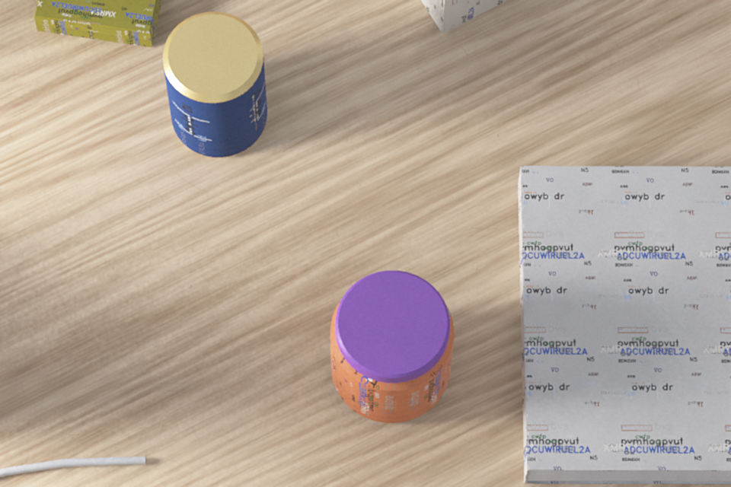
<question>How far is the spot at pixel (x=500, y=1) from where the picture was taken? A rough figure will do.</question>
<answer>Approximately 2.1 metres</answer>
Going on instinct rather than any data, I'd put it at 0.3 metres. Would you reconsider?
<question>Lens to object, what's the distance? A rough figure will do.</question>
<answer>Approximately 2.1 metres</answer>
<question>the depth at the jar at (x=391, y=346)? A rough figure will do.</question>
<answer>Approximately 1.9 metres</answer>
